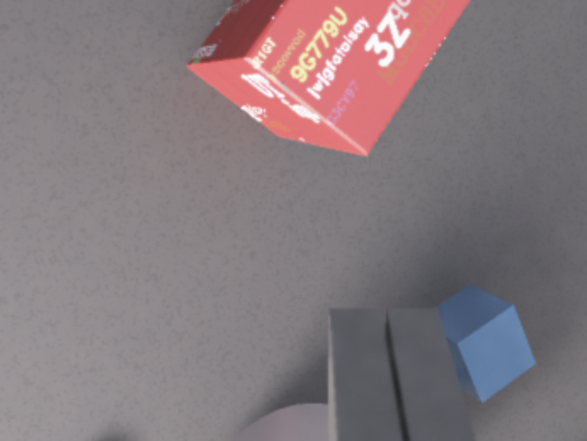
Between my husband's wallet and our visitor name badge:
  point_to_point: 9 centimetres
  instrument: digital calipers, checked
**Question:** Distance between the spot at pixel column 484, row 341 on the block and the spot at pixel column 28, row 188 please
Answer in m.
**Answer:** 0.184

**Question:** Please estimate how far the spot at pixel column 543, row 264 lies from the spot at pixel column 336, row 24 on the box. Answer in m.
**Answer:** 0.191

